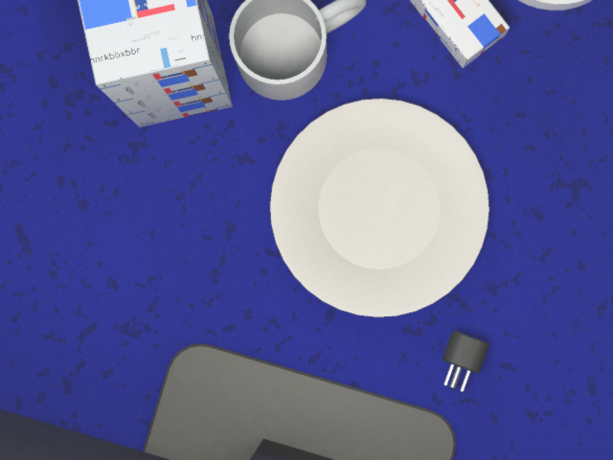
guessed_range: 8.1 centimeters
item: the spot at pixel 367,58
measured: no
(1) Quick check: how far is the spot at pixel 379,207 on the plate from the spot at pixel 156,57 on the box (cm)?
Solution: About 27 cm
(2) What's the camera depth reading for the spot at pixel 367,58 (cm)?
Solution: About 122.6 cm
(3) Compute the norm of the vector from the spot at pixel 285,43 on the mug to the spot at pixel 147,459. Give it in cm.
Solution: About 33.1 cm
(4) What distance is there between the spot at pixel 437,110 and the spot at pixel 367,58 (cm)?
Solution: About 6.5 cm
